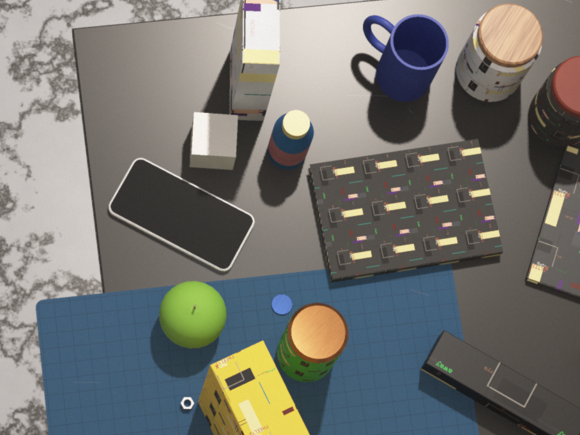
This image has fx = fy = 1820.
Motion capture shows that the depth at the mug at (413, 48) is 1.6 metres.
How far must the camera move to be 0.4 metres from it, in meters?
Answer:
1.2 metres
